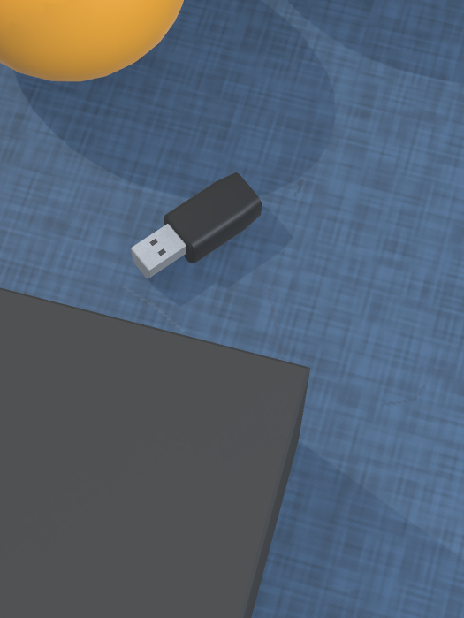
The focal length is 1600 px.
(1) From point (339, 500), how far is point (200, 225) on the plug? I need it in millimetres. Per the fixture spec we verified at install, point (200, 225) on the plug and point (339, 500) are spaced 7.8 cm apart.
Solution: 78 mm
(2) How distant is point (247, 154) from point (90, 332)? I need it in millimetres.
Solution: roughly 95 mm
